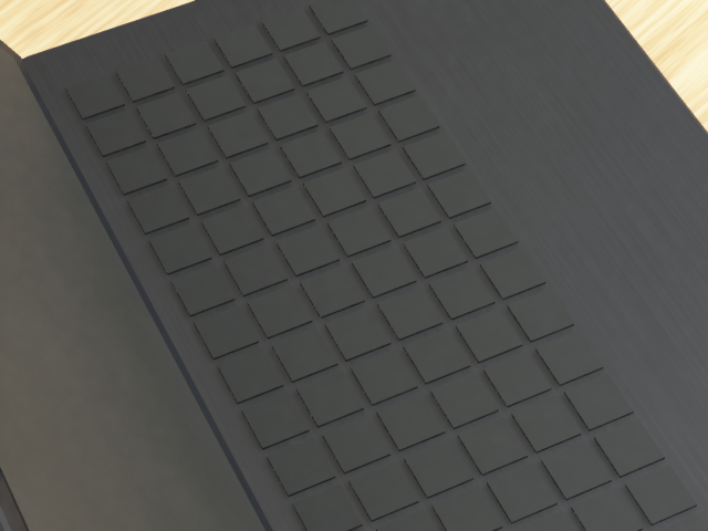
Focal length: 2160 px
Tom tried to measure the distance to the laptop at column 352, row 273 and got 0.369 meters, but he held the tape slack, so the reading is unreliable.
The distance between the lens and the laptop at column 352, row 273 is 0.714 meters.
